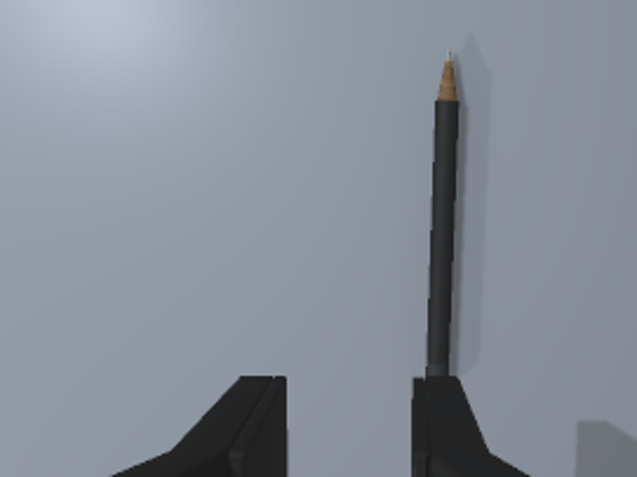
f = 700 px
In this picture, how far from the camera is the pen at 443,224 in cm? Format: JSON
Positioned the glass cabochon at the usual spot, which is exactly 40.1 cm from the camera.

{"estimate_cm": 22.9}

